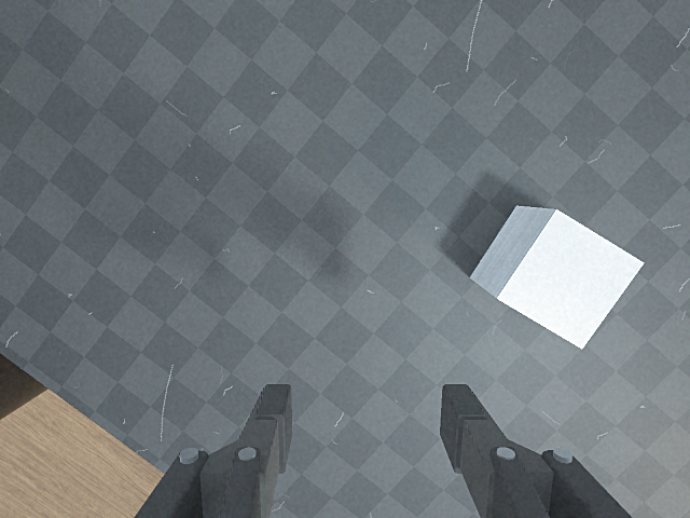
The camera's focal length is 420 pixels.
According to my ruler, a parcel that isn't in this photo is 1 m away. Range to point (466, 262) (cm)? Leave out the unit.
24.6
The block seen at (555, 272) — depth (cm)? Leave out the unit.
19.7
